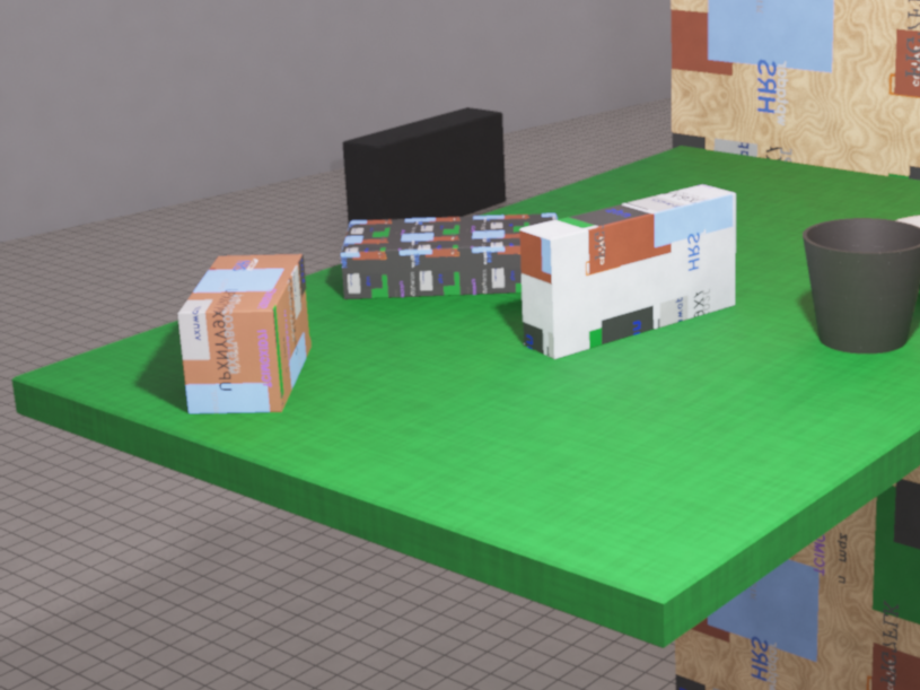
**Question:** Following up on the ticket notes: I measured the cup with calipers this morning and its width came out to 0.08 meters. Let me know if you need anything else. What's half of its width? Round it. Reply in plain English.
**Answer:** It works out to 0.04 meters.

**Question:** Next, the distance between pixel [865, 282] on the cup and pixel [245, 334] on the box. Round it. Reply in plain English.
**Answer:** 0.45 meters

